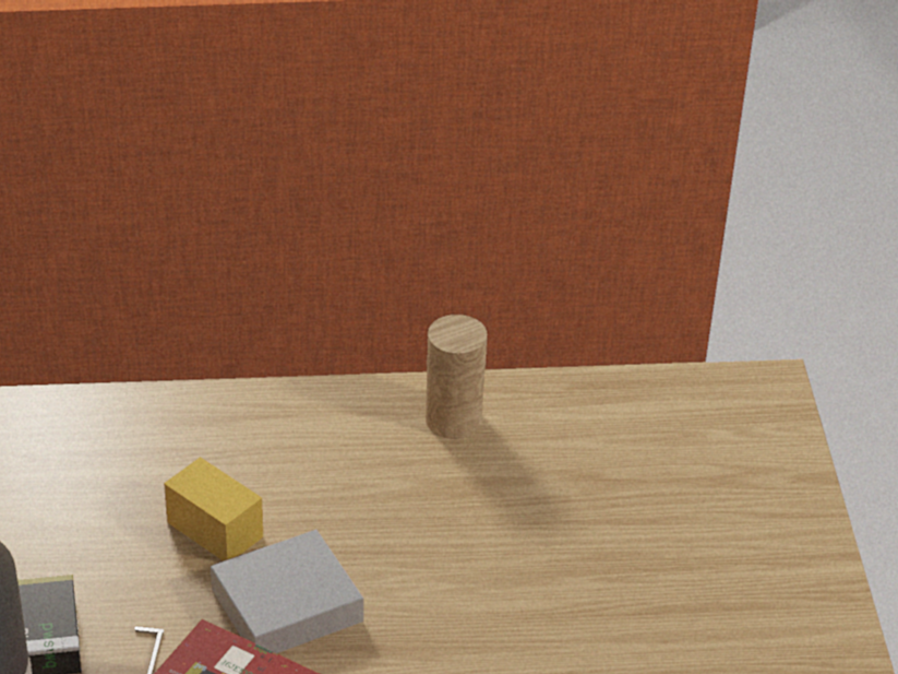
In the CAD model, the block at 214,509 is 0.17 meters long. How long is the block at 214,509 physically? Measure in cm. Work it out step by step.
Physical span = 17.0 cm (from the question)
So the length is 17.0 cm.
